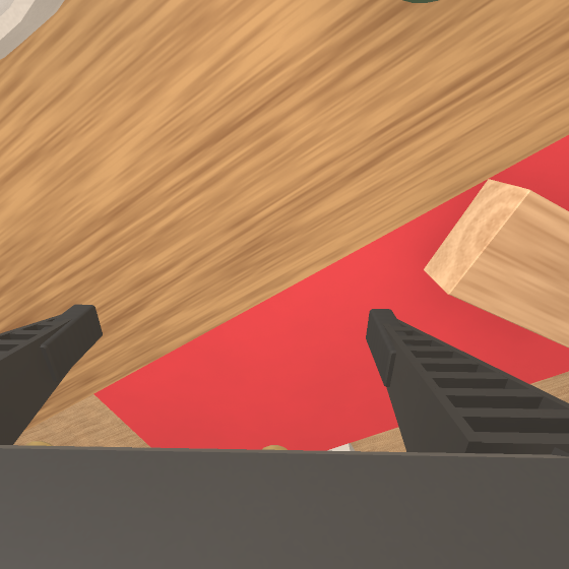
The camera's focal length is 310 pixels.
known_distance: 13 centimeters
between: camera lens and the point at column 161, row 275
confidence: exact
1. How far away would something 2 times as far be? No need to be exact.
26 centimeters
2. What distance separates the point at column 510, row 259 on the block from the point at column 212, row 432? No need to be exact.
16 centimeters
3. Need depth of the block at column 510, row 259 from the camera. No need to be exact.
10 centimeters
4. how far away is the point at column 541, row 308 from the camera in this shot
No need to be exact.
11 centimeters
